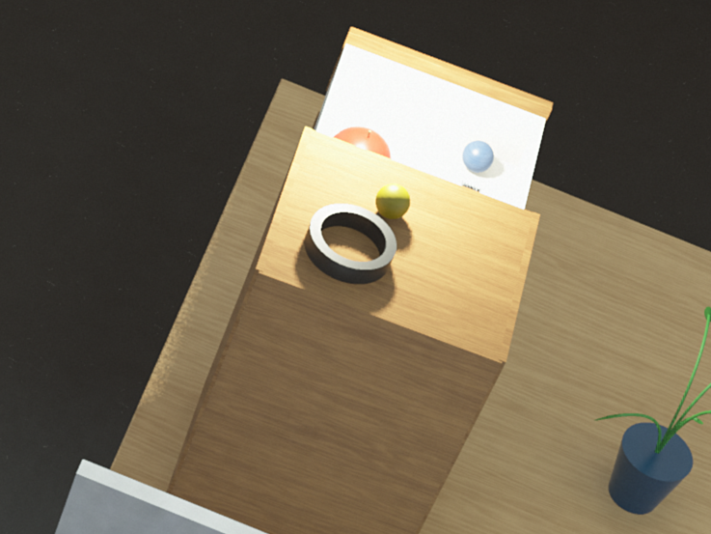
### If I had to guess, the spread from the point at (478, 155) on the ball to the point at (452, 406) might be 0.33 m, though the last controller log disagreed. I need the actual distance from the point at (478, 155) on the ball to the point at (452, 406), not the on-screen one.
Close to 0.41 m.

